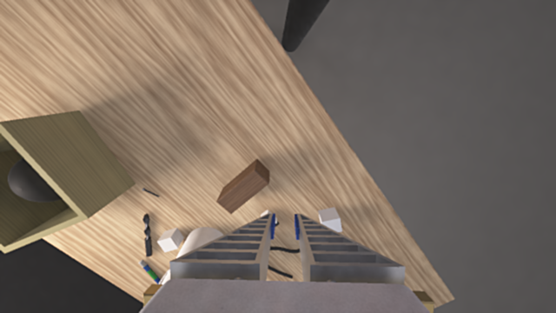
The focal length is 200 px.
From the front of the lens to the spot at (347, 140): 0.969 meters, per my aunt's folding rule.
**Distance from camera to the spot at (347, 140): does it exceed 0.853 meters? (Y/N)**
Y

